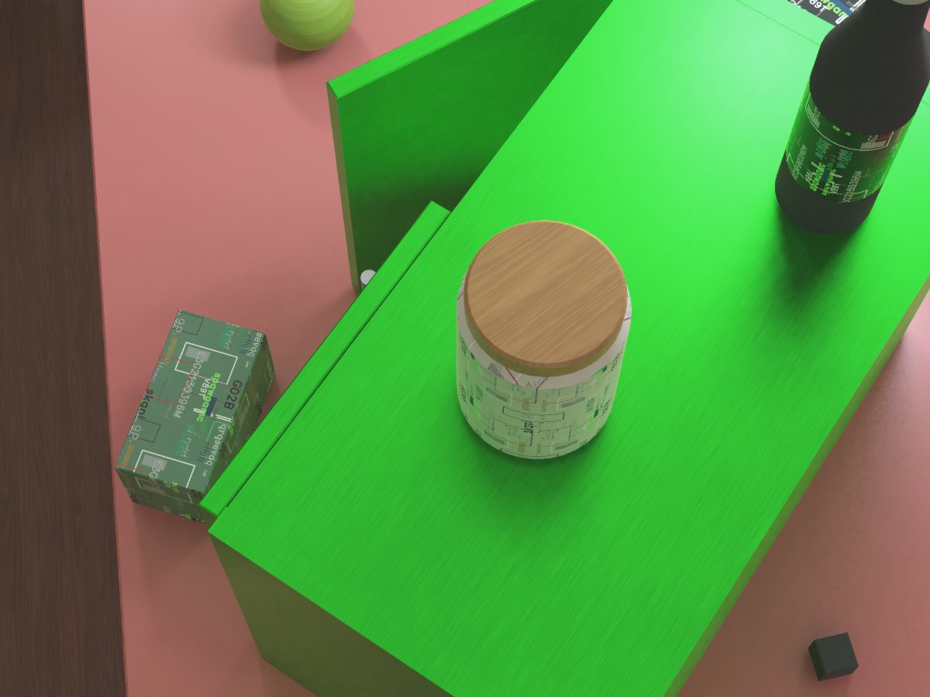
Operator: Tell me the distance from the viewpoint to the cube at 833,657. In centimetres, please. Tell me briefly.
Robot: The distance from the camera to the cube at 833,657 is 122.4 cm.
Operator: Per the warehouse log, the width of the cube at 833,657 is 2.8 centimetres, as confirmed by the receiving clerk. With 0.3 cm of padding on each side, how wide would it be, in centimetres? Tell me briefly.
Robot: Going by the figure you gave, it's 3.4 cm.
